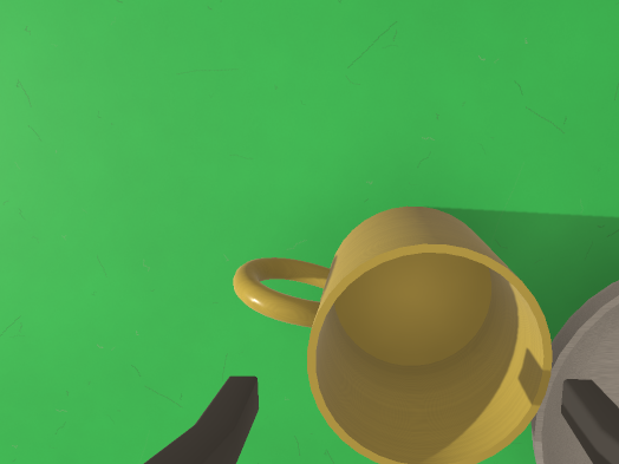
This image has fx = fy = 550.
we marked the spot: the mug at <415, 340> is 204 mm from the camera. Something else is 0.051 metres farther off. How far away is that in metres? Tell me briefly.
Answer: That comes to 0.255 metres.
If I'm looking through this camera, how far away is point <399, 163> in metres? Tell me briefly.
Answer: The depth is 0.195 metres.
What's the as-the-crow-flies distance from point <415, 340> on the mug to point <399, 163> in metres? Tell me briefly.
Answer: Straight line: 0.067 metres.
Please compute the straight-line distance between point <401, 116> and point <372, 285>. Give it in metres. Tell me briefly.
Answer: I get 0.062 metres.
